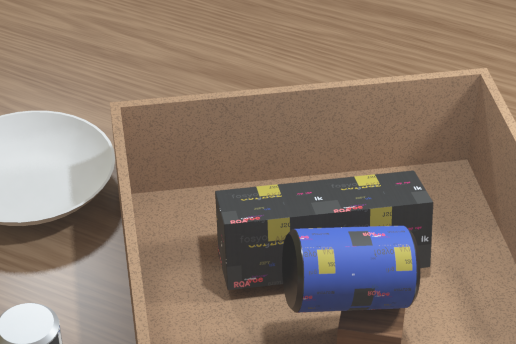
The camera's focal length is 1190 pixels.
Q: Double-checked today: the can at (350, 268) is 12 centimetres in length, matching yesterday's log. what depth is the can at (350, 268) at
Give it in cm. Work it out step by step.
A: True size ≈ 12.0 cm (from the question)
Edges: (282, 271), (420, 265)
Apparent size = sqrt((420 - 282)^2 + (271 - 265)^2) = 138 px
Depth = focal length * true size / apparent size = 1190 * 12.0 / 138 = 103.5 cm
